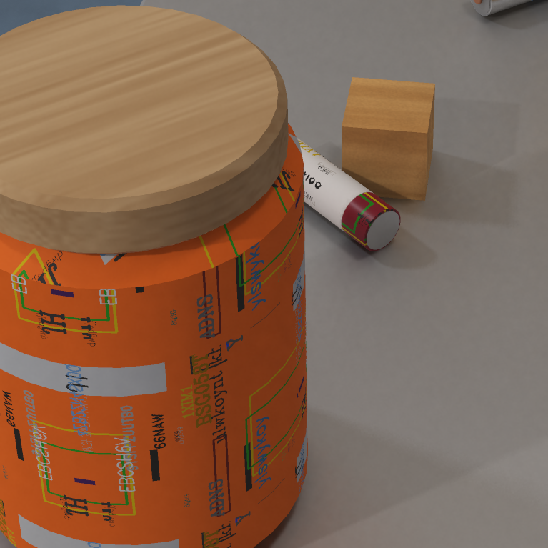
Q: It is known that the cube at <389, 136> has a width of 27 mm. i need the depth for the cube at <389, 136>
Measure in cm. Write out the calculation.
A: Actual size ~ 2.7 cm (as stated)
Edges: (341, 135), (432, 142)
Size in the image = sqrt((432 - 341)**2 + (142 - 135)**2) = 91 px
Focal length ~ 1970 px
Distance from the camera = focal length * actual size / size in the image = 1970 * 2.7 / 91 = 58.5 cm
